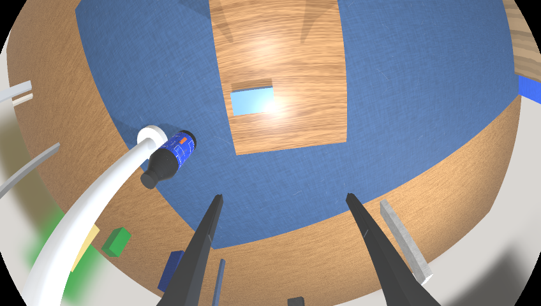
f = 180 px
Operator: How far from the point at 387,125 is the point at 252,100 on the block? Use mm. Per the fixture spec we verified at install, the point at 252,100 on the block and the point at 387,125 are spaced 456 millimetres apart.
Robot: 456 millimetres.
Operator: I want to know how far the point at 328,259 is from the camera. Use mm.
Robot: 2377 millimetres.
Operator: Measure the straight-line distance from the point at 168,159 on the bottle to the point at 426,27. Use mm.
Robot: 924 millimetres.
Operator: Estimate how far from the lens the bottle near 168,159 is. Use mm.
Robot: 385 millimetres.
